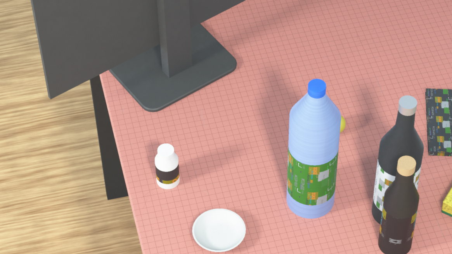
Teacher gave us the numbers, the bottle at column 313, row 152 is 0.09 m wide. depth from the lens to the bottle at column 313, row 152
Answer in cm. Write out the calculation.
Physical size ~ 9.0 cm (your figure)
Edges: (288, 147), (338, 150)
Size in the image = sqrt((338 - 288)**2 + (150 - 147)**2) = 50 px
Focal length ~ 1270 px
Depth = focal length * physical size / size in the image = 1270 * 9.0 / 50 = 228.6 cm
